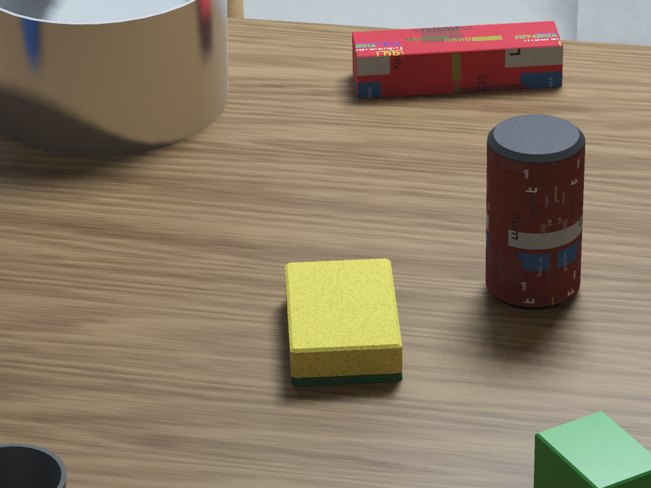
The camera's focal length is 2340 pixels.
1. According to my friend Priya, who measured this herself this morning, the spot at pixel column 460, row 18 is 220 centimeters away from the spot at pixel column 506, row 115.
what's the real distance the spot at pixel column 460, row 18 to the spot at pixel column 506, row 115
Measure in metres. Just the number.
2.2
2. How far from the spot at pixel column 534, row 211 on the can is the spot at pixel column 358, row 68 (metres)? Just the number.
0.49
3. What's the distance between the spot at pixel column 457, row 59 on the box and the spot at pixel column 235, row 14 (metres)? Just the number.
1.13
